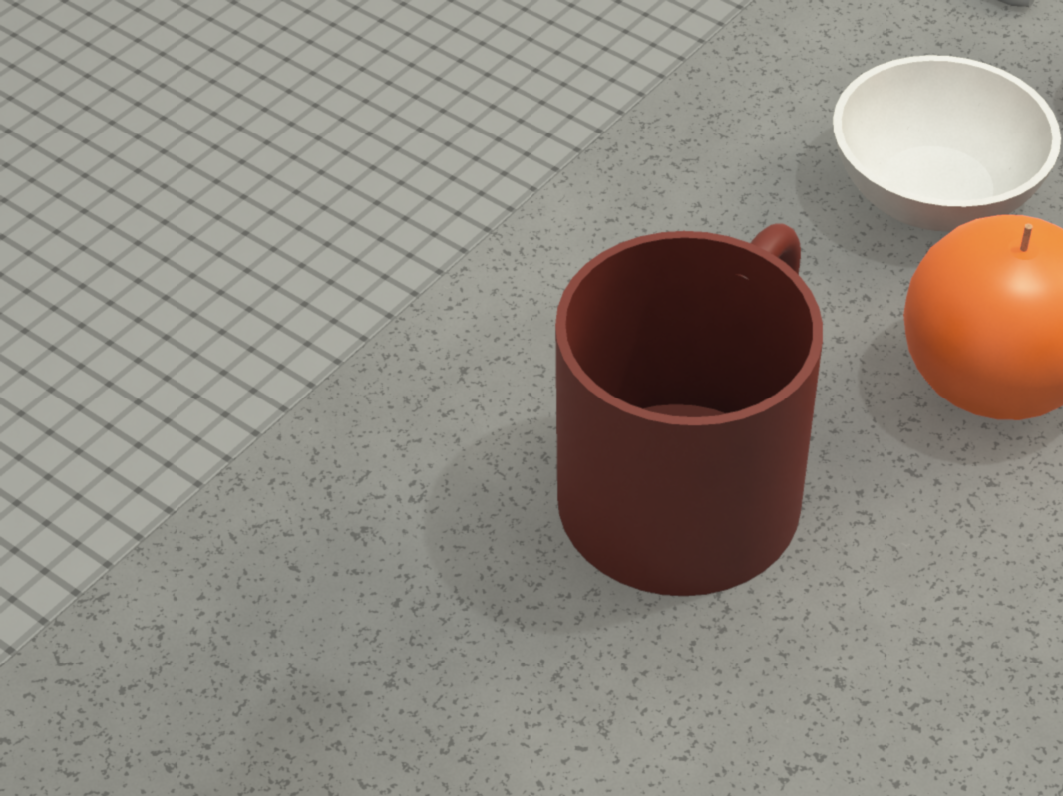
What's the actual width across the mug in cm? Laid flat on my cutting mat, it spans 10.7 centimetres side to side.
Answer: 10.7
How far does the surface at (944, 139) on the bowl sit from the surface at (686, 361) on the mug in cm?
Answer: 23.5
